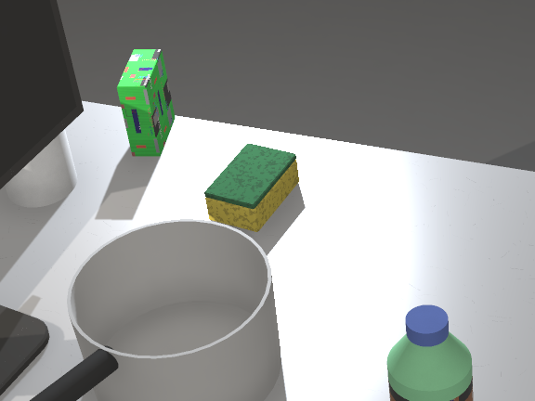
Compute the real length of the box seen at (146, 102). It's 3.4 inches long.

3.4 inches

